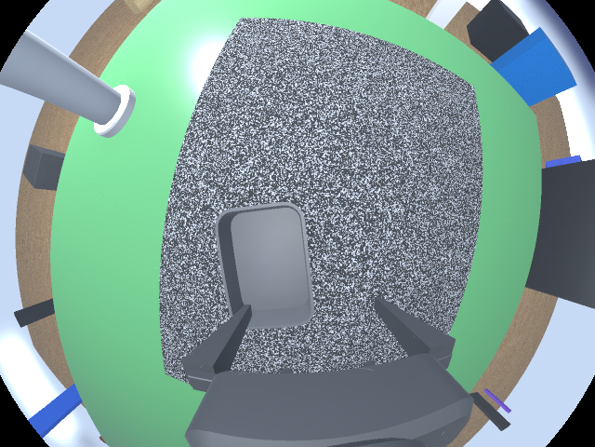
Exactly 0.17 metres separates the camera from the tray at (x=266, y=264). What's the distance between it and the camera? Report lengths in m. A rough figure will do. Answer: 0.17
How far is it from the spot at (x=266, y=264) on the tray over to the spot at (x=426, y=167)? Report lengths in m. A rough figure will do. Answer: 0.18
